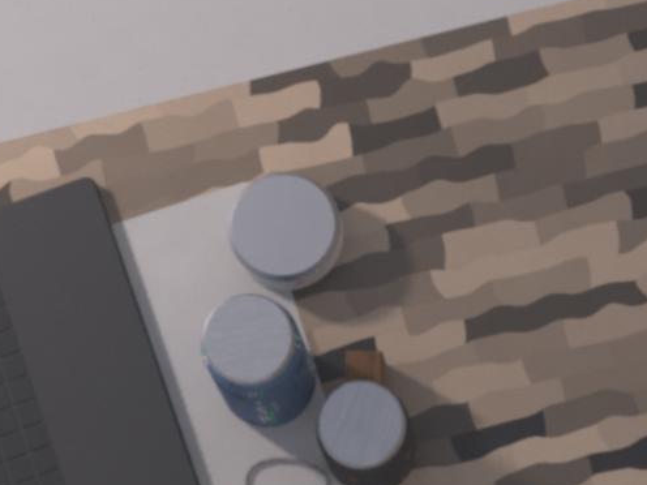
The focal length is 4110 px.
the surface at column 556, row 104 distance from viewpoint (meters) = 3.1
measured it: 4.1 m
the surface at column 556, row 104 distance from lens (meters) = 4.1
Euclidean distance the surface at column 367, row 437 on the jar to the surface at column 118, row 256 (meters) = 0.35
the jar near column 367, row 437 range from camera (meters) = 3.9
